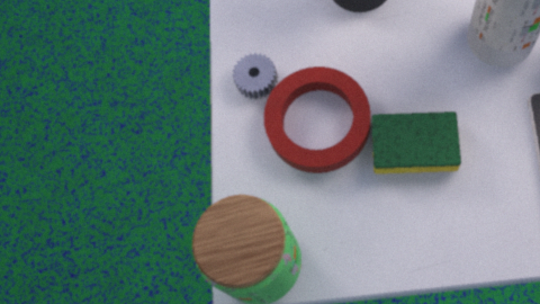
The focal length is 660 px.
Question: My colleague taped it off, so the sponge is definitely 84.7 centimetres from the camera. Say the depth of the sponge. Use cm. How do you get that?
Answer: Distance ≈ 84.7 cm, as given
Answer: 84.7 cm
